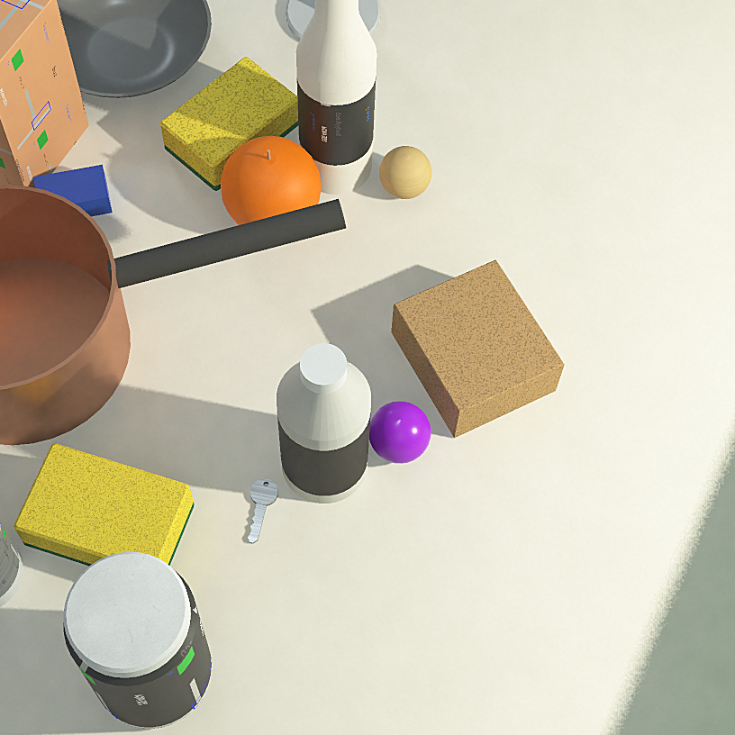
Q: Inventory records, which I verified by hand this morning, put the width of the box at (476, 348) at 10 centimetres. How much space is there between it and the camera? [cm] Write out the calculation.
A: Real span = 10.0 cm (from the question)
Edge pixels: (419, 380), (531, 313)
Span in pixels = sqrt((531 - 419)^2 + (380 - 313)^2) = 131 px
Focal length: about 1330 px
Distance = focal length * real span / span in pixels = 1330 * 10.0 / 131 = 101.5 cm
